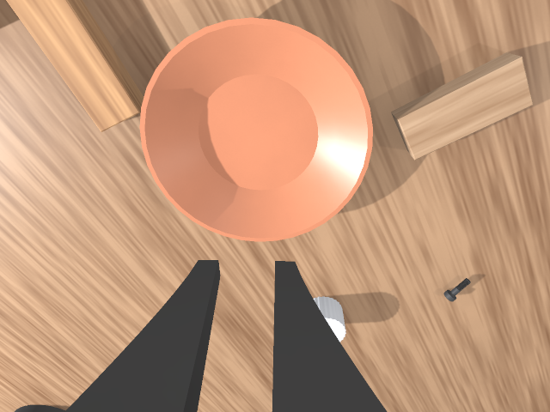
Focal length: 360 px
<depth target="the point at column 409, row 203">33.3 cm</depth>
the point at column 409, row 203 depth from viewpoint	33.3 cm
